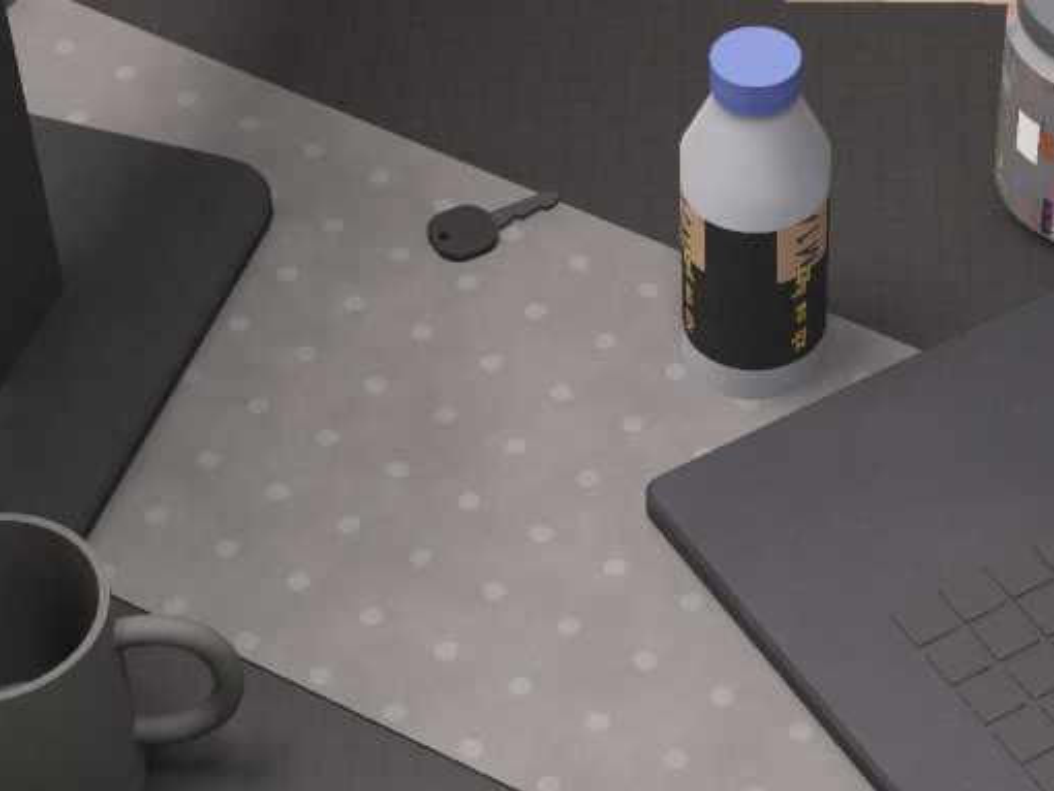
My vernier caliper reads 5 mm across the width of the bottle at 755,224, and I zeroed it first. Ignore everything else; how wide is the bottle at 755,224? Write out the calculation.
5 mm can't be right, so I'll go by the picture.
Depth: about 114.7 cm
Endpoints: (680, 213), (827, 213)
Apparent size = 827 - 680 = 147 px
Focal length: about 3390 px
True size = depth * apparent size / focal length = 114.7 * 147 / 3390 = 5.0 cm
